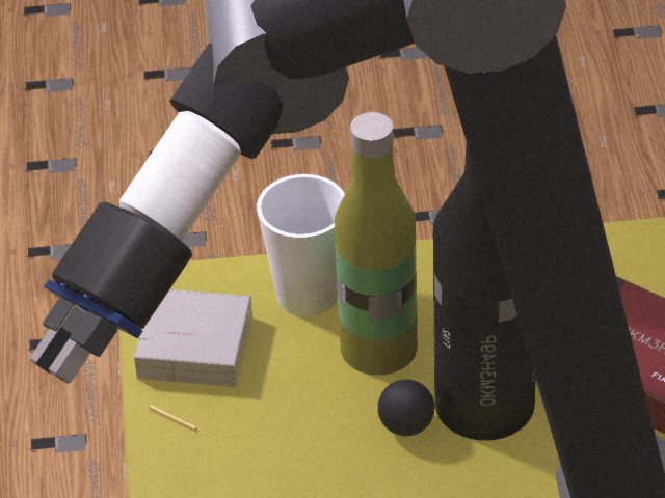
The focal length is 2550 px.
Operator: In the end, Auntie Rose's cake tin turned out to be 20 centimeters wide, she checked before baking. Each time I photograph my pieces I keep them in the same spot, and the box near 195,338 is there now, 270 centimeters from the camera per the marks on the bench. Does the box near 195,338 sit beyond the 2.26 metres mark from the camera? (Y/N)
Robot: Y
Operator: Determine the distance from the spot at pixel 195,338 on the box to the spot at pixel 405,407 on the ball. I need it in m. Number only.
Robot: 0.25
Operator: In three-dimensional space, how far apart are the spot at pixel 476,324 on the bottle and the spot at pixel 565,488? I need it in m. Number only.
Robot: 0.24
